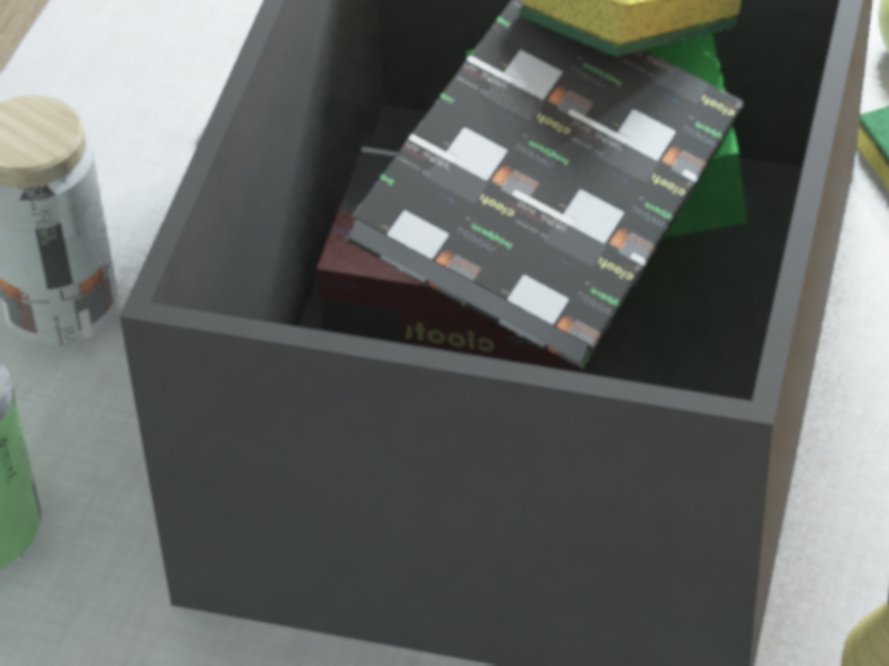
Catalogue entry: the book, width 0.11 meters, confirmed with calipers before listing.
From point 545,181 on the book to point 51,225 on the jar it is 0.23 meters.
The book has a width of 0.11 meters.
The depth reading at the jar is 1.15 meters.
